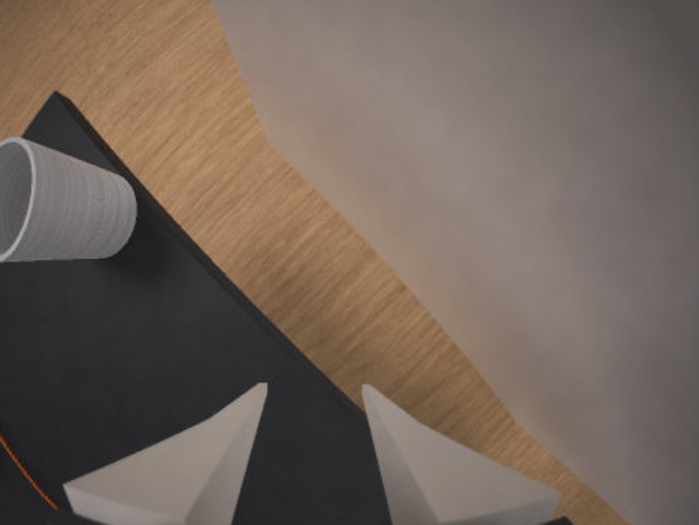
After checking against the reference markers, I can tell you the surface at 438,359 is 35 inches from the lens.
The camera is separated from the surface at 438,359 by 35 inches.
